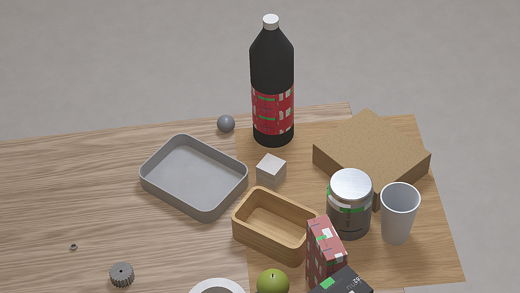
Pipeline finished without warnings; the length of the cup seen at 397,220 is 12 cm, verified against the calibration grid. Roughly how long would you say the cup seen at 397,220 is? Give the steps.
Real size ≈ 12.0 cm (given)
So the length is 12.0 cm.
